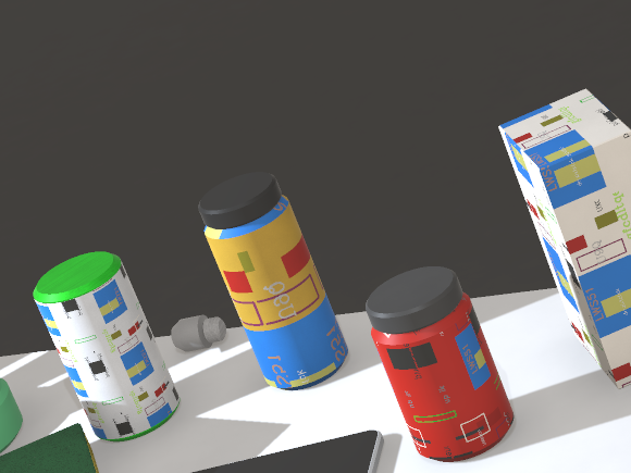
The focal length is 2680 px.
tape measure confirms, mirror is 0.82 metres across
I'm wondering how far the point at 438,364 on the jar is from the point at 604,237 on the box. 0.13 metres
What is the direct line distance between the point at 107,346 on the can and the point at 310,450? 0.18 metres
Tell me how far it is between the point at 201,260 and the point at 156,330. 0.22 metres
